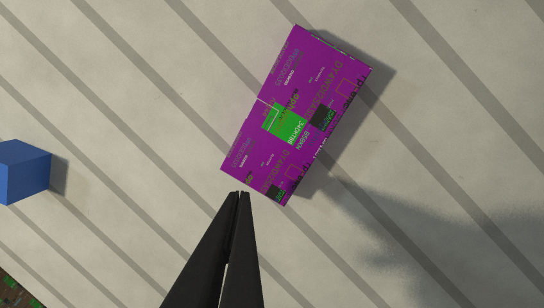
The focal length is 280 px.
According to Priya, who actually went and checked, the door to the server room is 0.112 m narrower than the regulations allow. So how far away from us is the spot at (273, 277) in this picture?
Close to 0.23 m.
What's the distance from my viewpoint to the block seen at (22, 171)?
It's roughly 0.214 m from the lens.
